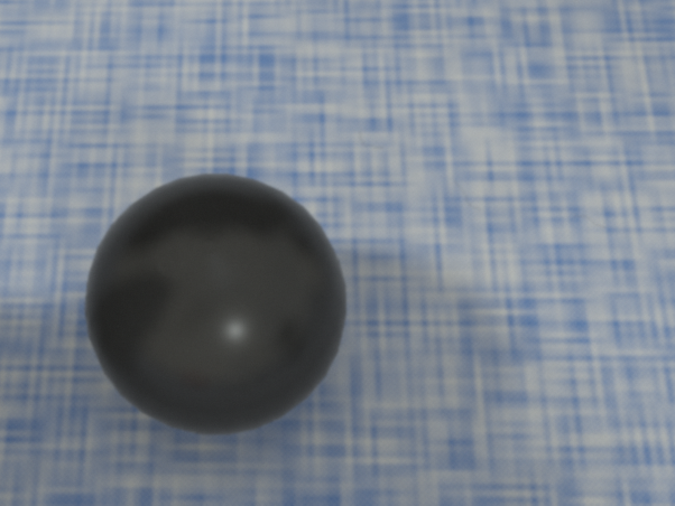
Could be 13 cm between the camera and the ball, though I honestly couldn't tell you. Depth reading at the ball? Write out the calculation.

Real span ≈ 6.4 cm
Edges: (98, 362), (331, 246)
Span in pixels = sqrt((331 - 98)^2 + (362 - 246)^2) = 260 px
Focal length ≈ 1160 px
Depth = focal length * real span / span in pixels = 1160 * 6.4 / 260 = 28.6 cm
